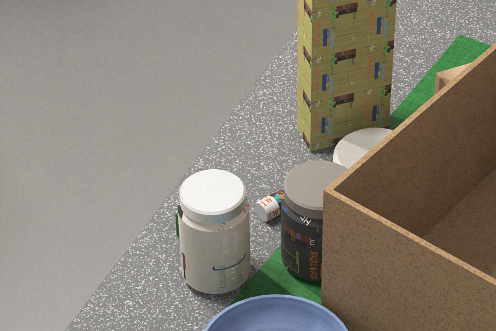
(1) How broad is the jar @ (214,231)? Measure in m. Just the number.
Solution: 0.06
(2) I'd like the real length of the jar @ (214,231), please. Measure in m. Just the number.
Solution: 0.12
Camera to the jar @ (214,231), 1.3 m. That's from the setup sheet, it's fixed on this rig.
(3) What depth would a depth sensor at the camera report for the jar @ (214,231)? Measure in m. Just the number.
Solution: 1.3
